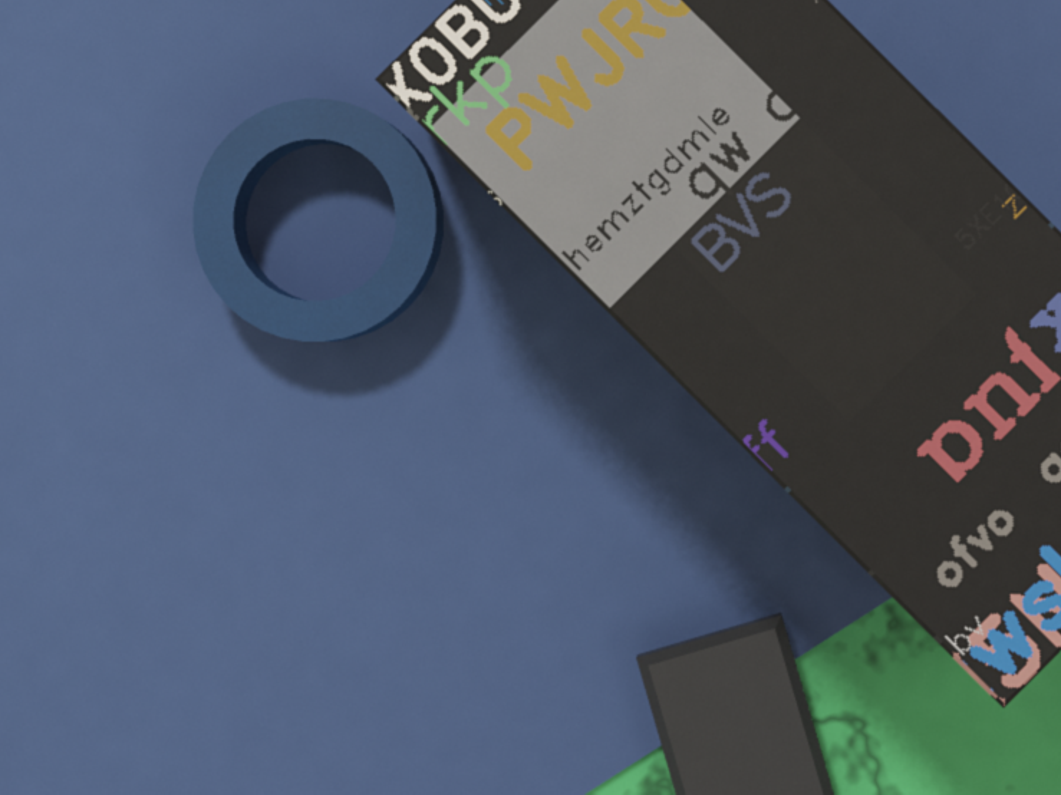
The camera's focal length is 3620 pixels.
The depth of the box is 25 inches.
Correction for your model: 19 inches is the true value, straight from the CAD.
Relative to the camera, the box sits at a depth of 19 inches.
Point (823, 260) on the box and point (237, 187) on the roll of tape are 4 inches apart.
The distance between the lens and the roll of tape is 21 inches.
